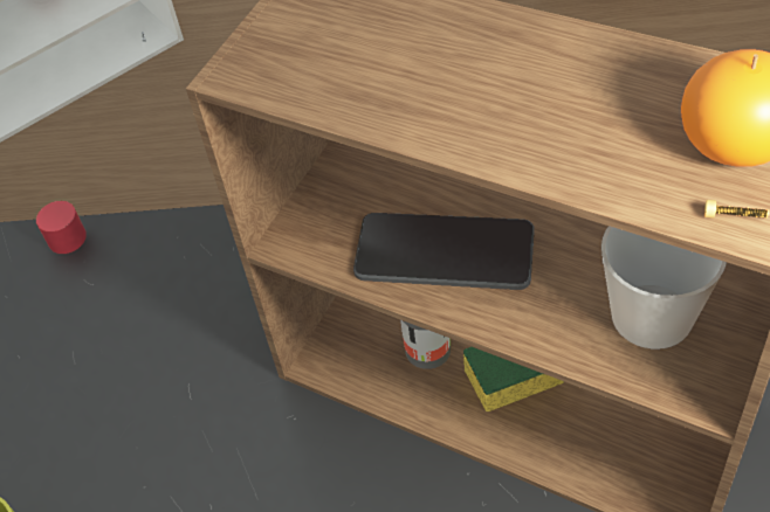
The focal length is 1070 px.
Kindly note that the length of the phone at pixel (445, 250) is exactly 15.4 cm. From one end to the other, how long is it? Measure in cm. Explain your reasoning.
Real size = 15.4 cm (from the question)
Answer: 15.4 cm
